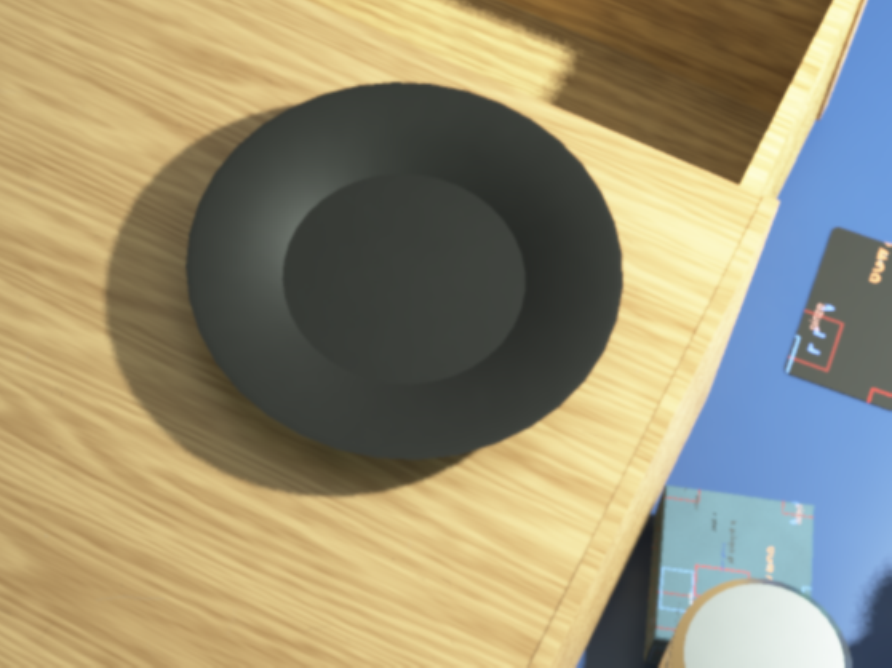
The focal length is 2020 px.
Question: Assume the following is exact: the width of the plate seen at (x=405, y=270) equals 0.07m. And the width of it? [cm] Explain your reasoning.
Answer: Physical size ≈ 7.0 cm, as given
So the width is 7.0 cm.
